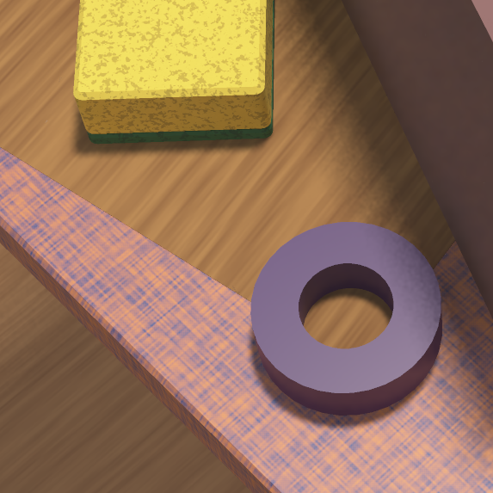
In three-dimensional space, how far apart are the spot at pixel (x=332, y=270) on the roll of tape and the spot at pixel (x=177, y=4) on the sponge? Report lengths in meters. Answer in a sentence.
I'd say 0.115 m.
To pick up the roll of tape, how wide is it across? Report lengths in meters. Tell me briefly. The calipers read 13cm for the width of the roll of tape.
0.13 m
